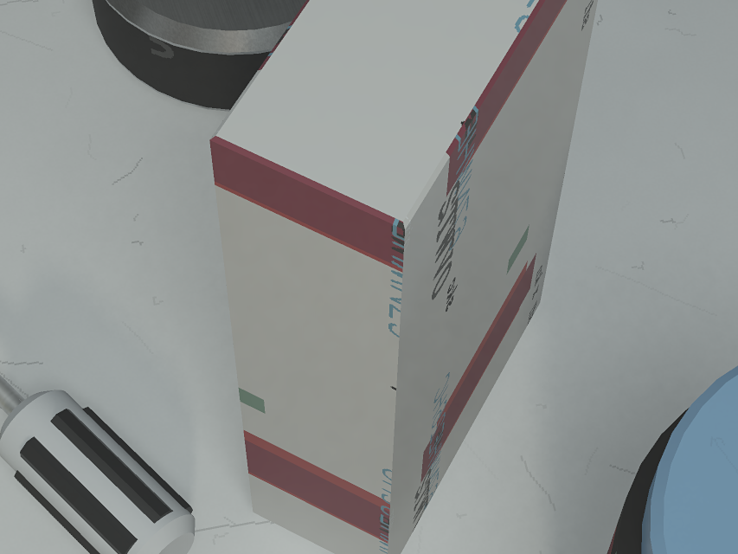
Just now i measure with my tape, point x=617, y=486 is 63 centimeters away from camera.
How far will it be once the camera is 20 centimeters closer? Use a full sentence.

That comes to 43 centimeters.

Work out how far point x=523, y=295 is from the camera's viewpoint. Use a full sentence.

The depth of point x=523, y=295 is 62 centimeters.

